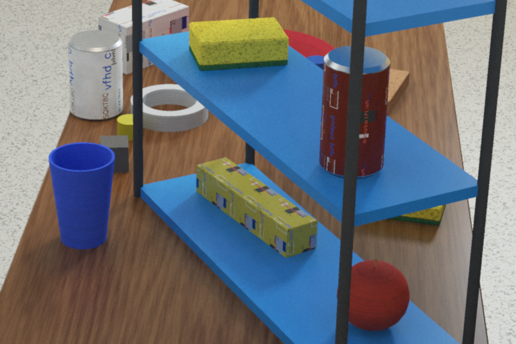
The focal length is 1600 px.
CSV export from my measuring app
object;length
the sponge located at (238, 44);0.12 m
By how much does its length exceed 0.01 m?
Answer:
0.11 m.
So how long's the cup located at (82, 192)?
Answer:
0.13 m.
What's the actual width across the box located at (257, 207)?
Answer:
0.06 m.
